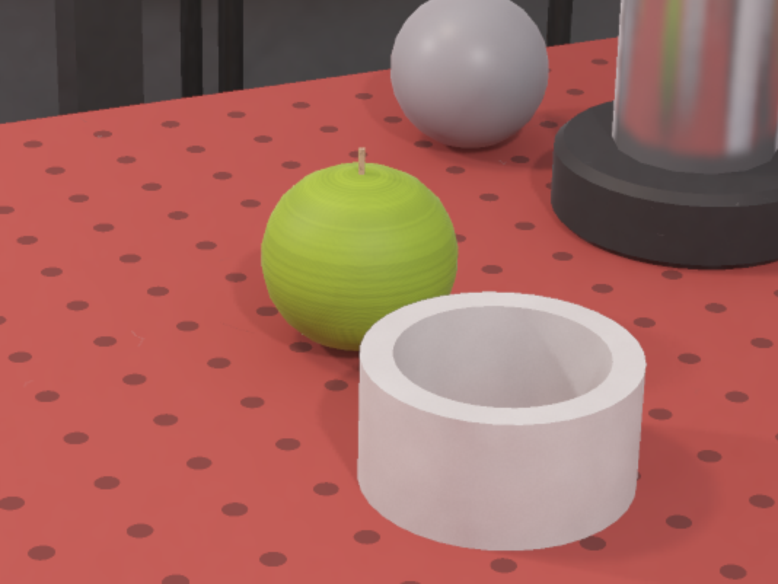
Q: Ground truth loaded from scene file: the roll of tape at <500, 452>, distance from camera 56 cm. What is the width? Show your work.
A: Distance ≈ 56.0 cm (given)
Edges: (359, 421), (640, 421)
Size in pixels = 640 - 359 = 281 px
Focal length ≈ 2280 px
Physical size = distance * size in pixels / focal length = 56.0 * 281 / 2280 = 6.9 cm
